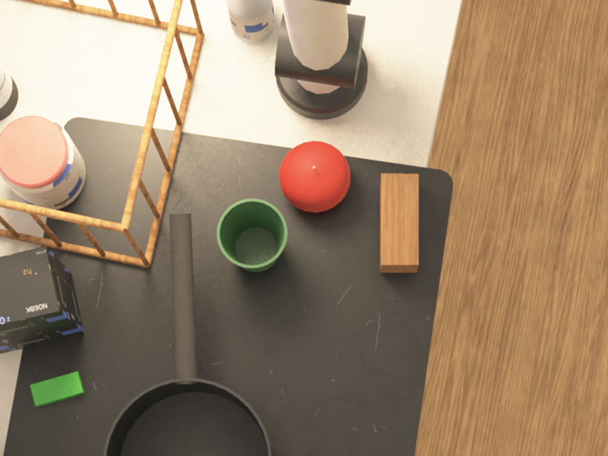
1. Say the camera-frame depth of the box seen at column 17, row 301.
About 1.78 m.
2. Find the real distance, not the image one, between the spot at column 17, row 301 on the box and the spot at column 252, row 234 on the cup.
About 0.3 m.
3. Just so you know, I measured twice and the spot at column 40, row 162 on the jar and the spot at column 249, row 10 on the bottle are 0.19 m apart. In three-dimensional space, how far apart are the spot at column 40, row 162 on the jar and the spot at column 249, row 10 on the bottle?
0.19 m, as you mentioned.
